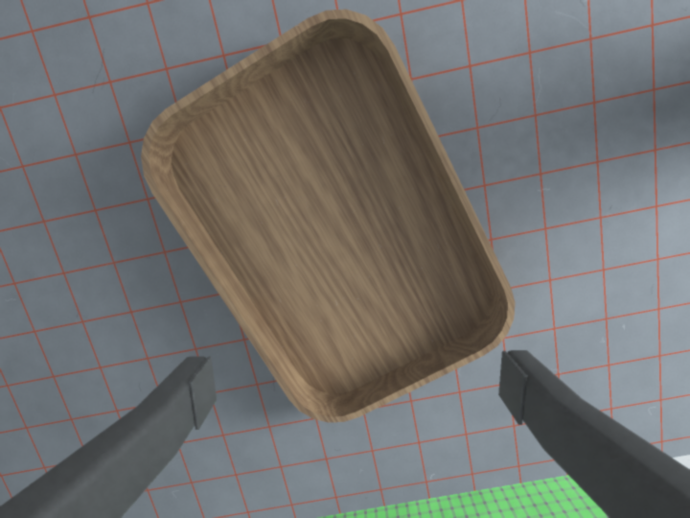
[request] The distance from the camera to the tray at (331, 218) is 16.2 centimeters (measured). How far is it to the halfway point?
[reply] 8.1 centimeters
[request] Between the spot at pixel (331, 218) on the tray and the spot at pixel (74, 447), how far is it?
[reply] 18.7 centimeters
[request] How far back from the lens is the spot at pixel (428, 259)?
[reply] 16.6 centimeters
